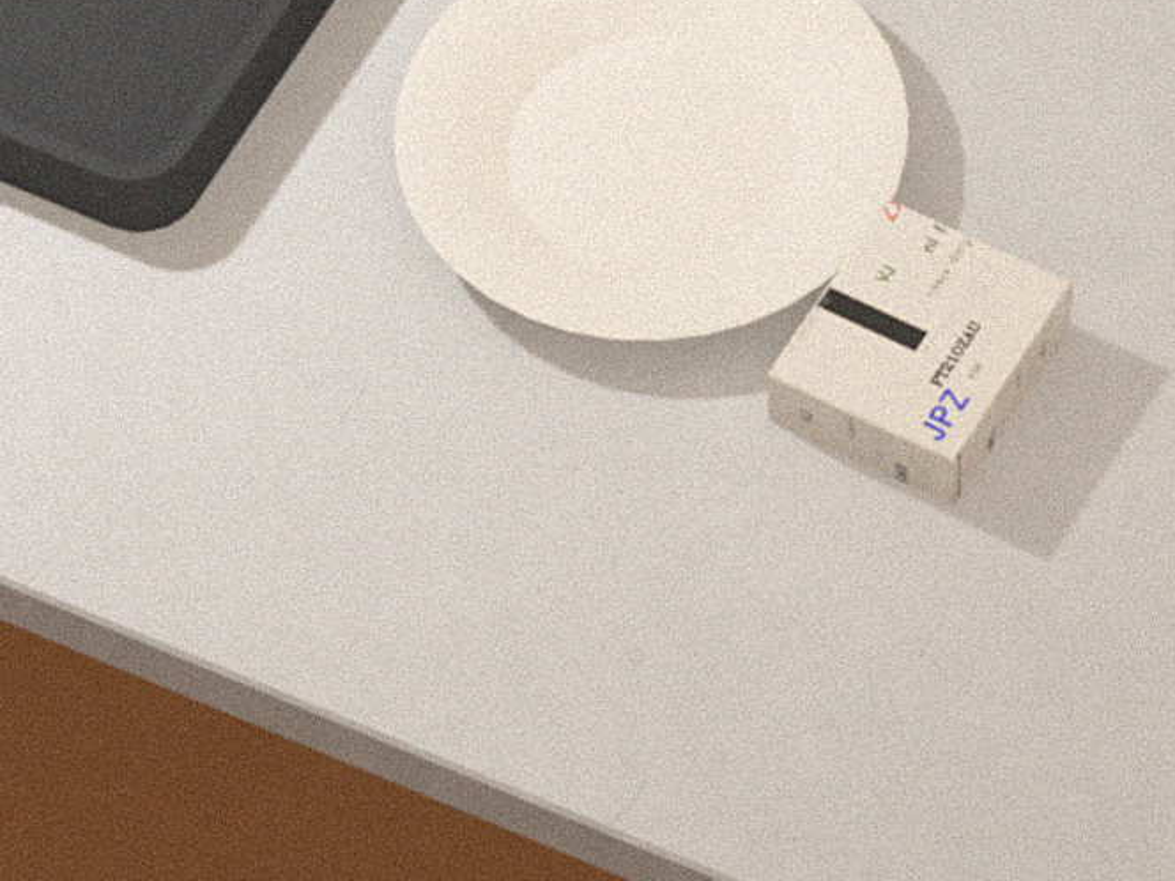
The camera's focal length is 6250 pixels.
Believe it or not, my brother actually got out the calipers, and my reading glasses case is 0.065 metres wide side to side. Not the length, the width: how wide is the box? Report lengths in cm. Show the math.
Distance ≈ 217.6 cm
Edge pixels: (827, 289), (1015, 413)
Size in the image = √((1015 - 827)² + (413 - 289)²) = 225 px
Physical size = distance · size in the image / focal length = 217.6 · 225 / 6250 = 7.8 cm
